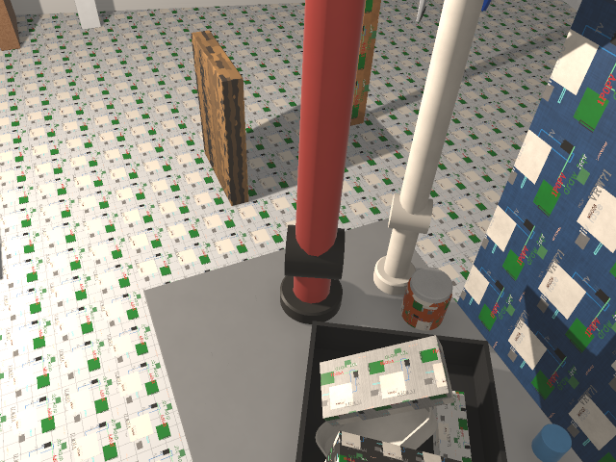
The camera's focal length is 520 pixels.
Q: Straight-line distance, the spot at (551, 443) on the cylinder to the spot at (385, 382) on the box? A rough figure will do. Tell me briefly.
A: I get 28 centimetres.
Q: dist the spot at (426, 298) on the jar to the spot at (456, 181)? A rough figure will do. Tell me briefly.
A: It's about 165 centimetres.
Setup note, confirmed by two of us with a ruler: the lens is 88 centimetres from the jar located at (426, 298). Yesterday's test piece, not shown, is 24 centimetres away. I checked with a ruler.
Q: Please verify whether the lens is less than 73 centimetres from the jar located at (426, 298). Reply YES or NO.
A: NO.
